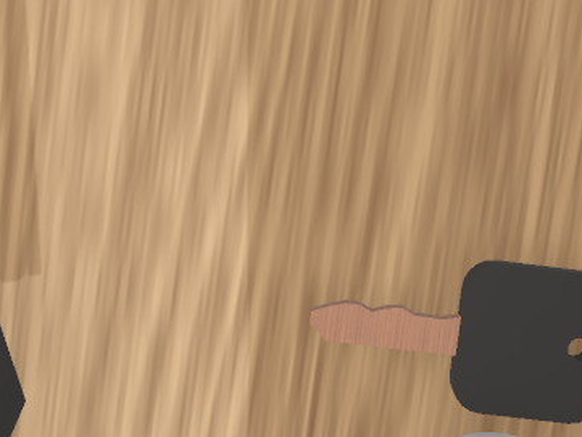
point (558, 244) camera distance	140 mm
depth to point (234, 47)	138 mm
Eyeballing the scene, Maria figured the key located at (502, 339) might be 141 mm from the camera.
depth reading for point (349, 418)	145 mm
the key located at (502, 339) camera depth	139 mm
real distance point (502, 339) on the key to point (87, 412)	72 mm
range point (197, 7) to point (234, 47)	9 mm
